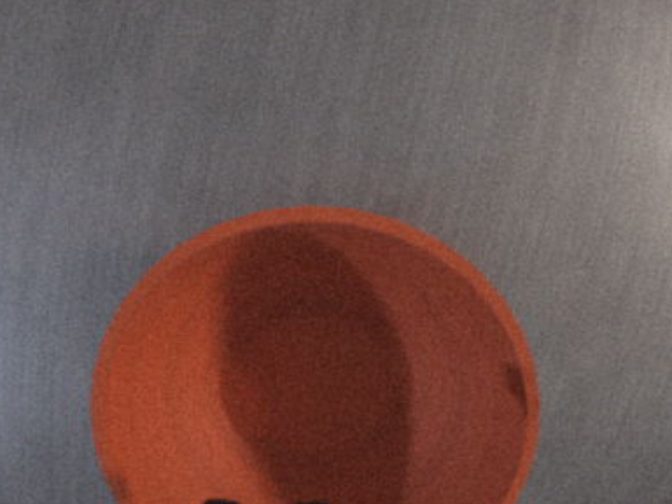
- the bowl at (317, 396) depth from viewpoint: 141 millimetres.
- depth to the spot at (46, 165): 136 millimetres.
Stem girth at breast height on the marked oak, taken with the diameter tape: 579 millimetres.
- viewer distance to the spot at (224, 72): 134 millimetres.
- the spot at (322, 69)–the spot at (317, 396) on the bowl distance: 89 millimetres.
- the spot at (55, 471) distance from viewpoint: 148 millimetres.
